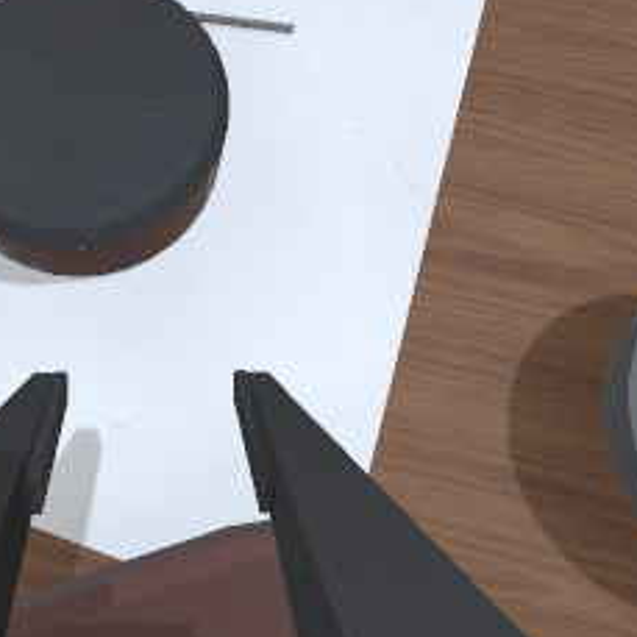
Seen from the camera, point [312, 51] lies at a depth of 8.2 inches.
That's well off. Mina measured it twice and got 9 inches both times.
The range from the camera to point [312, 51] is 9 inches.
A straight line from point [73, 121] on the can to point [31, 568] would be 5.2 inches long.
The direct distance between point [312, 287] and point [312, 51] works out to 3.5 inches.
